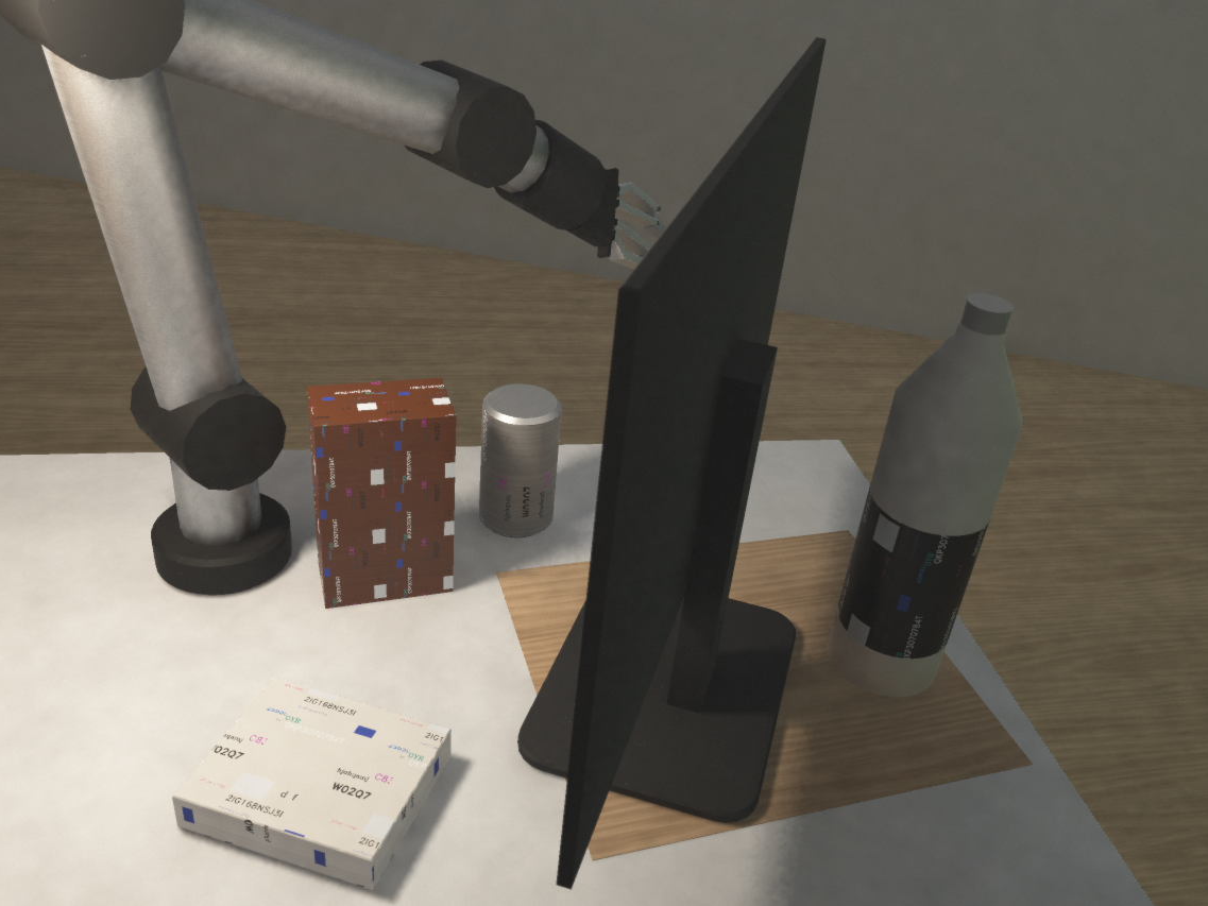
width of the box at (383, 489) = 4 in.
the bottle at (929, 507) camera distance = 29 in.
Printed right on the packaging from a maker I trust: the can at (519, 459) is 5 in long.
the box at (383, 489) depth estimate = 30 in.
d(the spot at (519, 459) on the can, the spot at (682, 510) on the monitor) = 12 in.
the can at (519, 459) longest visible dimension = 5 in.
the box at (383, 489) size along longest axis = 7 in.
